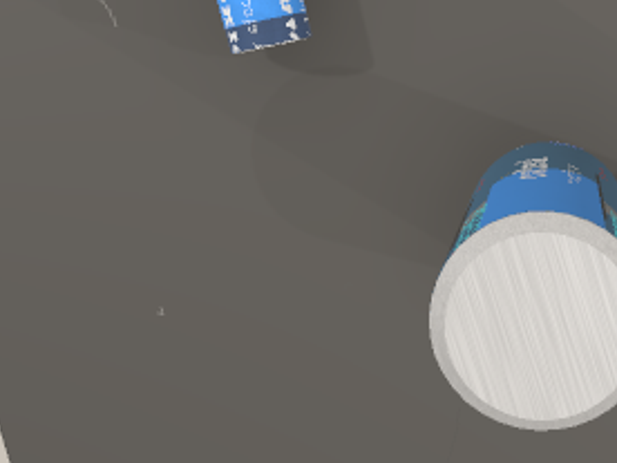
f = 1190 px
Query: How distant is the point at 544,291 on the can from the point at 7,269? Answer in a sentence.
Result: In the real scene, the point at 544,291 on the can and the point at 7,269 are separated by 23.2 cm, point to point.
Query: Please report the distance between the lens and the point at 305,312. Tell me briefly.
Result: The scene depth at the point at 305,312 is 42 cm.
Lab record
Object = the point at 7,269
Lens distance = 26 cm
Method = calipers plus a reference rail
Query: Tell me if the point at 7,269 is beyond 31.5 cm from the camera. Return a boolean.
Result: False
